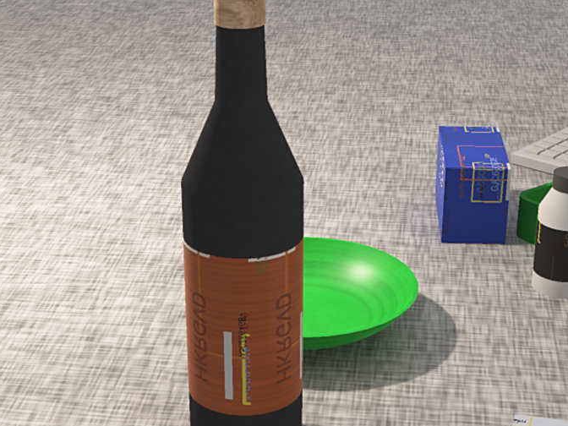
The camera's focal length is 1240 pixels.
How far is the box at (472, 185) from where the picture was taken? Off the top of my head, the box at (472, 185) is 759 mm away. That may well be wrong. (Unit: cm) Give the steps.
True size ~ 6.9 cm
Endpoints: (435, 184), (509, 185)
Apparent size = sqrt((509 - 435)**2 + (185 - 184)**2) = 74 px
Distance = focal length * true size / apparent size = 1240 * 6.9 / 74 = 115.6 cm
